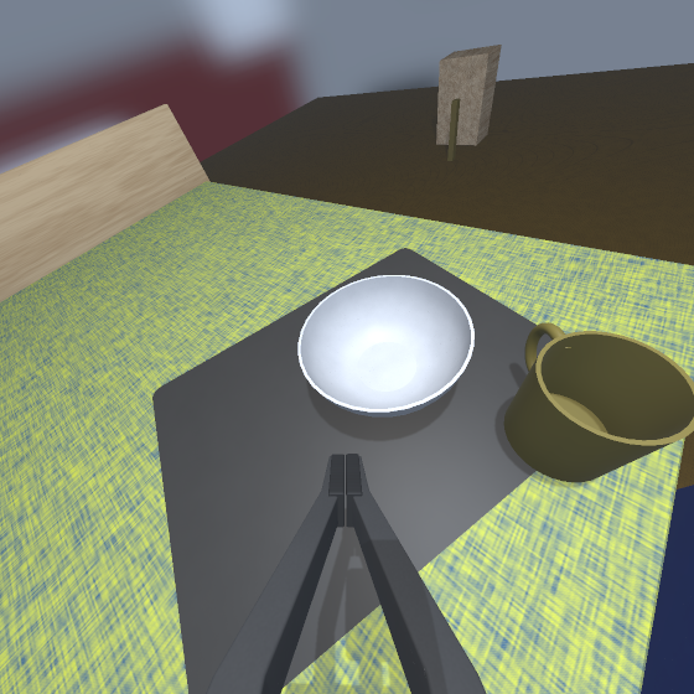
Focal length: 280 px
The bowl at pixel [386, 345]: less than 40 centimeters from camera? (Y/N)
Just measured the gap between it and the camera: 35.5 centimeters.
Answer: Y
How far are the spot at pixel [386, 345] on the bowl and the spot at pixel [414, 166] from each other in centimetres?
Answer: I get 262.1 centimeters.
